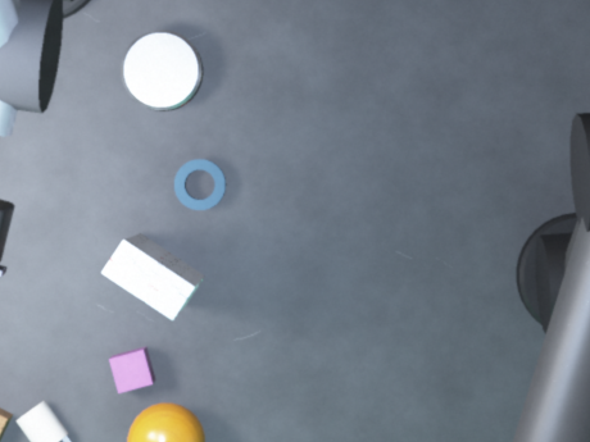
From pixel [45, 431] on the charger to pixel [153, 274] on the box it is 0.9 feet.
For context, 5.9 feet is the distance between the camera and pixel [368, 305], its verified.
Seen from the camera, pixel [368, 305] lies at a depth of 5.9 feet.
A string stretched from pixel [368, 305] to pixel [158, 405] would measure 0.8 feet.
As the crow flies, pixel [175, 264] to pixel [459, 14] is 1.3 feet.
